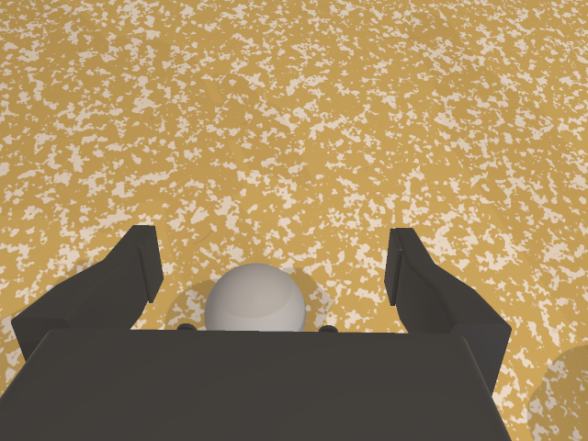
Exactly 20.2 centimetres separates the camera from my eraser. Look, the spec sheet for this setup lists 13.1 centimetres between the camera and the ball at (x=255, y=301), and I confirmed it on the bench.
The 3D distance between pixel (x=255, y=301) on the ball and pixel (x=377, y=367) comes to 6.1 centimetres.
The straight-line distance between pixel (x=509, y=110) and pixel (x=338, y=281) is 12.3 centimetres.
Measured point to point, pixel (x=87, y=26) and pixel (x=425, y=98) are 16.7 centimetres apart.
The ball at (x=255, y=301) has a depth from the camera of 13.1 centimetres.
